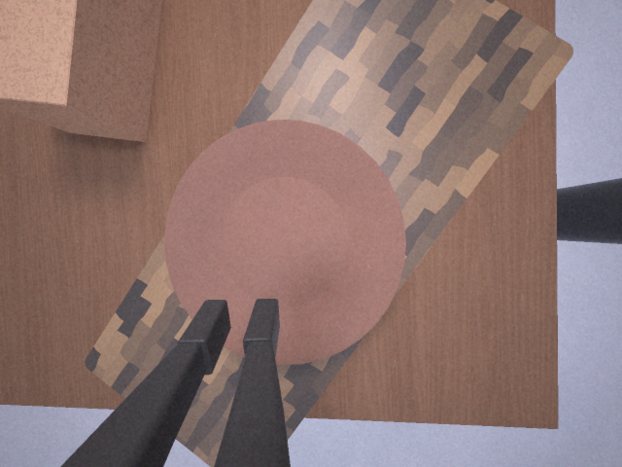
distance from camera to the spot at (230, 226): 0.243 meters.
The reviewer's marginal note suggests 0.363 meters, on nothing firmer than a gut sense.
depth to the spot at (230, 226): 0.243 meters.
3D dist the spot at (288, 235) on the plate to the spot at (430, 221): 0.143 meters.
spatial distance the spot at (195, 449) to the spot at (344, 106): 0.407 meters.
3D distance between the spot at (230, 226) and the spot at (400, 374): 0.233 meters.
